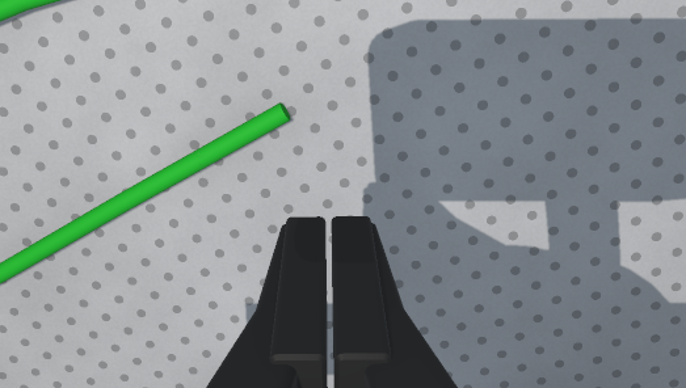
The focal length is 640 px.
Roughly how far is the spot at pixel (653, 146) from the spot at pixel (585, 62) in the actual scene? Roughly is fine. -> 3 cm.
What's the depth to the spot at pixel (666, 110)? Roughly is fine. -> 17 cm.
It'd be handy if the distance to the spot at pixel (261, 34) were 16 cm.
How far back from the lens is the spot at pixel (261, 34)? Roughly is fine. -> 17 cm.
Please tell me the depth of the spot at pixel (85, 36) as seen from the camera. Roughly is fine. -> 17 cm.
